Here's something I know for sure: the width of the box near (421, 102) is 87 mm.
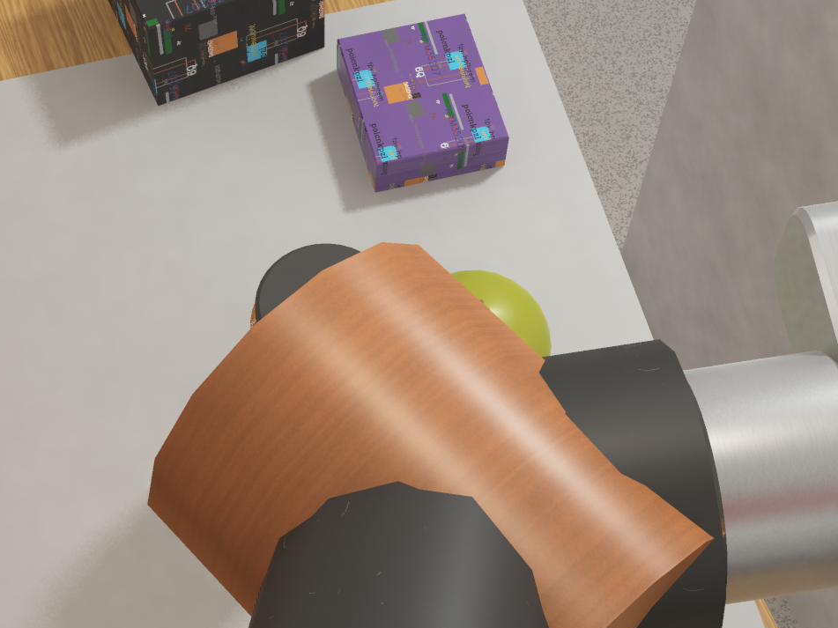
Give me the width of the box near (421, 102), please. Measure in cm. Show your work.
Real size = 8.7 cm (as stated)
So the width is 8.7 cm.
